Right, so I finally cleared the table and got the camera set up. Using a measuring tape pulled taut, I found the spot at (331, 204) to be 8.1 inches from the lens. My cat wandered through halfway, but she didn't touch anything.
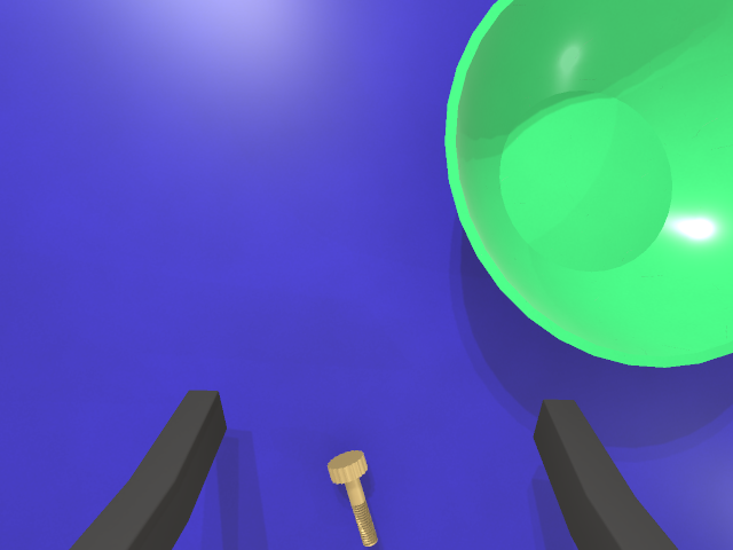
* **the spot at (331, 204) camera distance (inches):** 8.1
